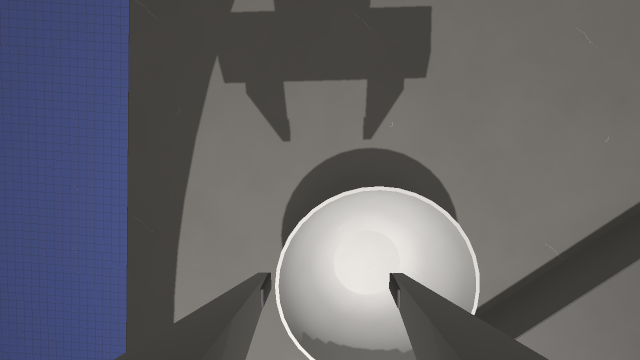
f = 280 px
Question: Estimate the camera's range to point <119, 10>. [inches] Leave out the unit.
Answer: 34.9

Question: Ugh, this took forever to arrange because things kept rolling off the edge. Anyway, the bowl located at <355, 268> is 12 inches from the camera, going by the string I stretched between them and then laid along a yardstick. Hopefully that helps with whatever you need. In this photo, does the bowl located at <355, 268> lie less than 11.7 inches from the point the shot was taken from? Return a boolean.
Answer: false

